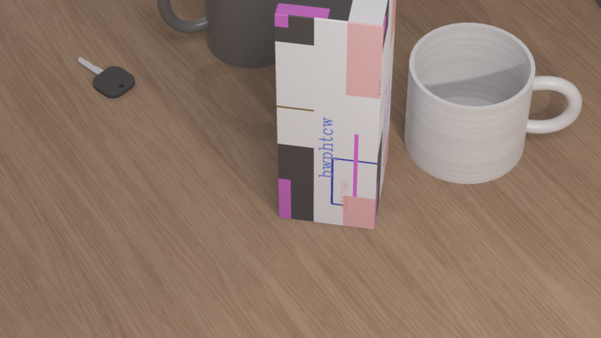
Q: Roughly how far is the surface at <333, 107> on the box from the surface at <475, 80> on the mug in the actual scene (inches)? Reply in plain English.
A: Approximately 7.4 inches.
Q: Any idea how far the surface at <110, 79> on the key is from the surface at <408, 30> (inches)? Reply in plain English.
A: Close to 9.4 inches.
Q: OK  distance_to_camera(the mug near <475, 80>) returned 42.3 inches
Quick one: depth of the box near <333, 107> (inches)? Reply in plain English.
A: It's 36.6 inches away.
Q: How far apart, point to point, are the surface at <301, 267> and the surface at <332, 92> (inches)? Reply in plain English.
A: It comes to 5.1 inches.
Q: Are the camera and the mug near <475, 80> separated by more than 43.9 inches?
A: no
